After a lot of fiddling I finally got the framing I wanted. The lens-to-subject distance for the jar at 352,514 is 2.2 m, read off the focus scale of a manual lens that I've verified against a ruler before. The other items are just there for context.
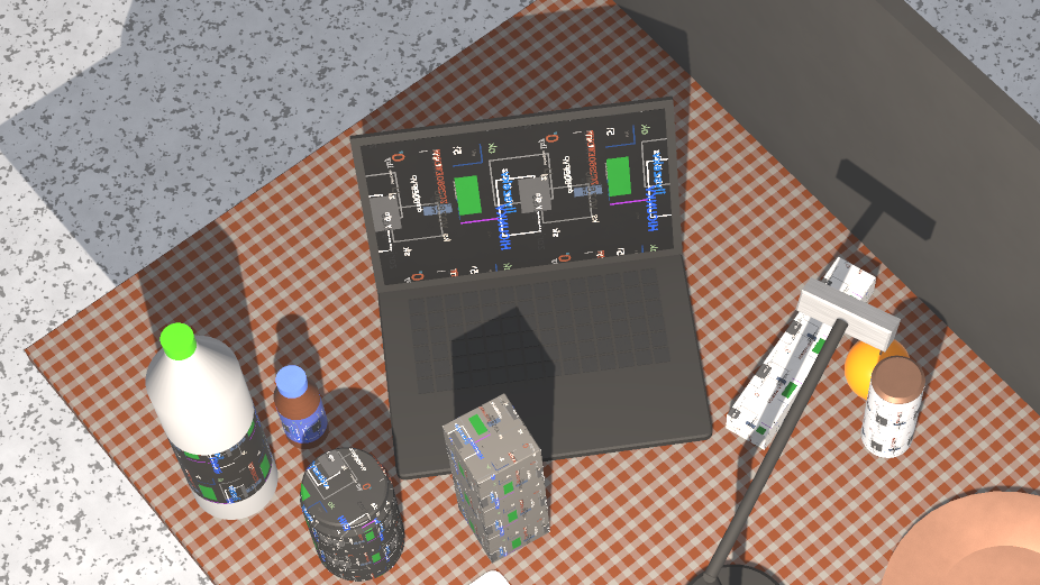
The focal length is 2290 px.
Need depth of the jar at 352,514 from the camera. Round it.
It's 2.2 m.

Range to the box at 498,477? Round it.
2.2 m from the camera.

